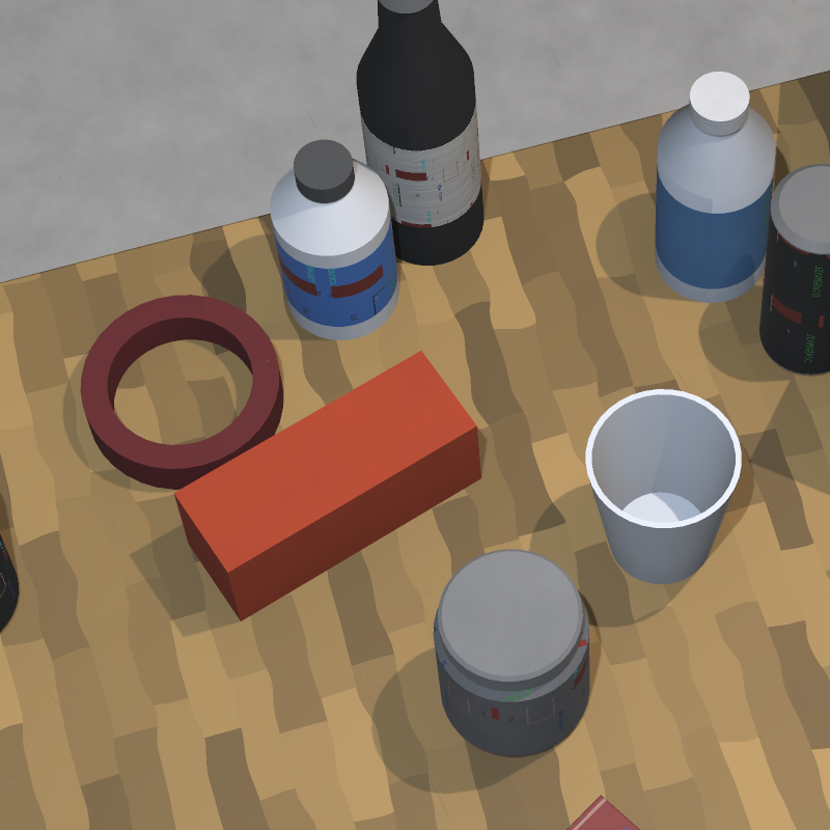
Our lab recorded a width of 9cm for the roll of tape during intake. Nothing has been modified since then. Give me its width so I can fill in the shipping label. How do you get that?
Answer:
Real size ≈ 9.0 cm (from the question)
No estimate is needed, so the answer is 9.0 cm.
